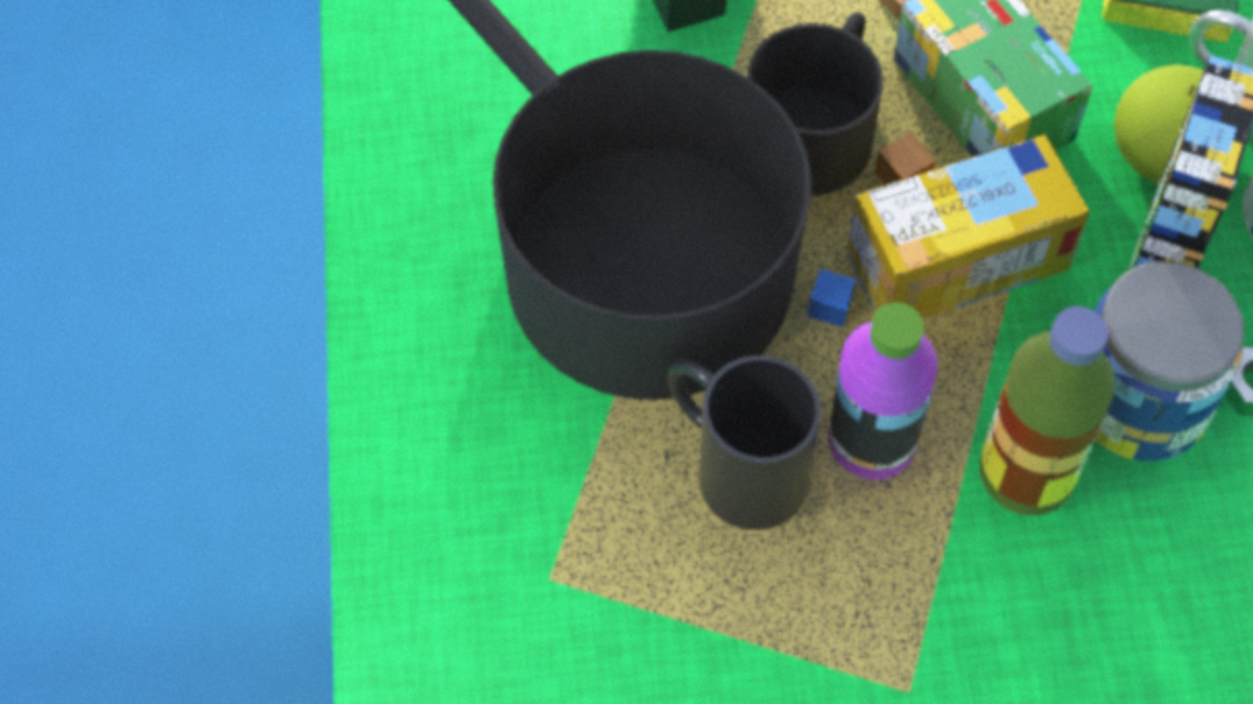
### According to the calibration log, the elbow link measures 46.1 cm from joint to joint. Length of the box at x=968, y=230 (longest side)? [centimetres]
roughly 15 centimetres

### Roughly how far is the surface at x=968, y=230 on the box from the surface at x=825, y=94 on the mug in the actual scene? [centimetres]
roughly 19 centimetres

